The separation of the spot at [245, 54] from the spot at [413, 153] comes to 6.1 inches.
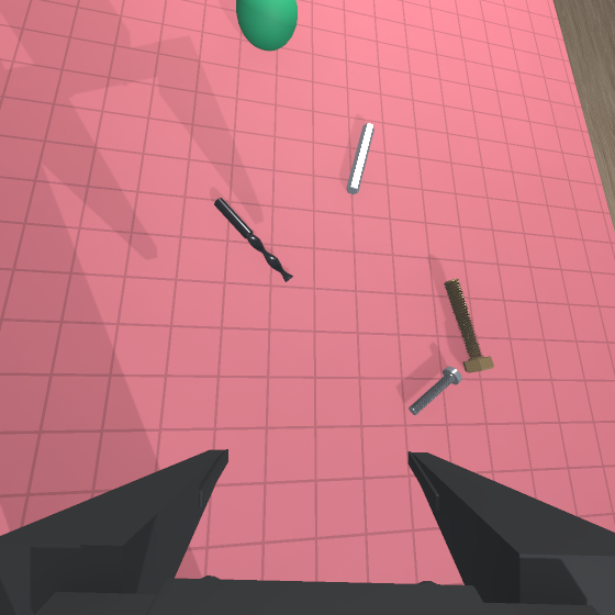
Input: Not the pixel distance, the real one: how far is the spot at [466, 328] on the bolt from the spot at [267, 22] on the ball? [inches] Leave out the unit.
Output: 10.1
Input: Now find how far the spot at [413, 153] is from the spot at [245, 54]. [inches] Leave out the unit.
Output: 6.1
